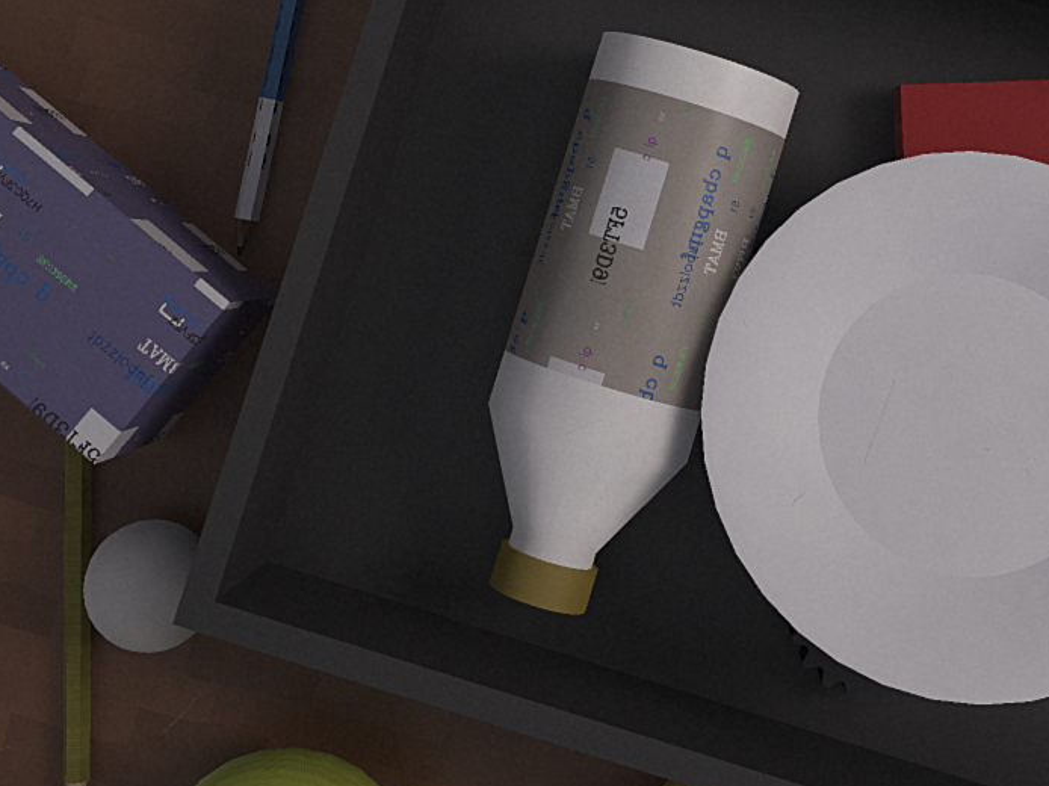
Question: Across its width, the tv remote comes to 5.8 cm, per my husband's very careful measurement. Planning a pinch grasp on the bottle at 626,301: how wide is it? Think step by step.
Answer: Depth ~ 55.9 cm
Opposite edges: (520, 299), (708, 356)
Span in pixels = sqrt((708 - 520)**2 + (356 - 299)**2) = 196 px
Focal length ~ 1900 px
True span = depth * span in pixels / focal length = 55.9 * 196 / 1900 = 5.8 cm
